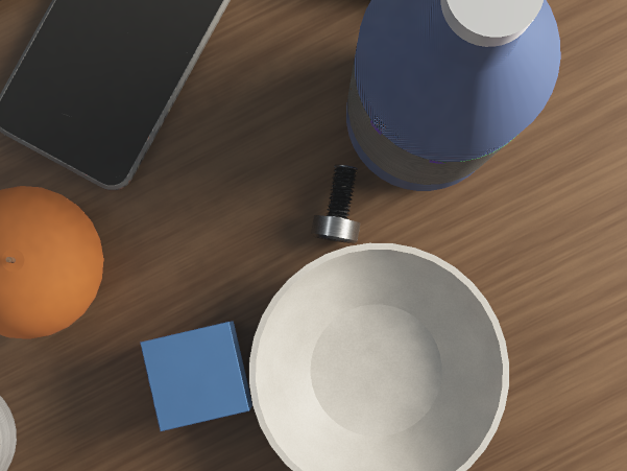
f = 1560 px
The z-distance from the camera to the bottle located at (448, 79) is 53.8 cm.
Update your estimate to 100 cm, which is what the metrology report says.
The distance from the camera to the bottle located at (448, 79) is 100 cm.
